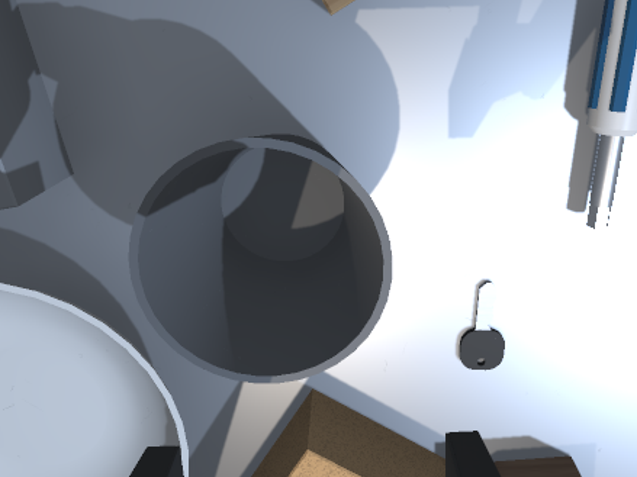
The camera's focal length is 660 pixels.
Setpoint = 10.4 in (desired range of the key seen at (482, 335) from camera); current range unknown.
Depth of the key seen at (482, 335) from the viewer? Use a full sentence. The camera is separated from the key seen at (482, 335) by 12.2 in.
